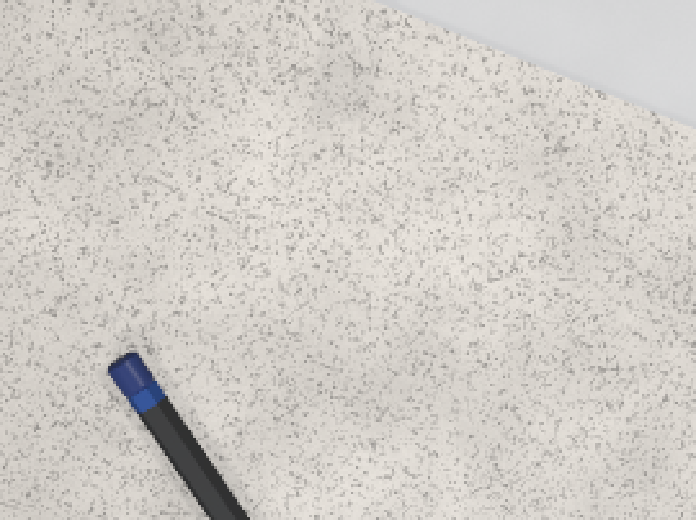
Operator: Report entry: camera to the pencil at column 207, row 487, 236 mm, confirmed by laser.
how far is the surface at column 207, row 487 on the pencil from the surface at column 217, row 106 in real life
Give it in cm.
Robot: 10 cm
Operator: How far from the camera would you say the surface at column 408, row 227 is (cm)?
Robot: 24.2 cm
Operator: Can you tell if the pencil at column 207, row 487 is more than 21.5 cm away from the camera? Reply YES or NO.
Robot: YES
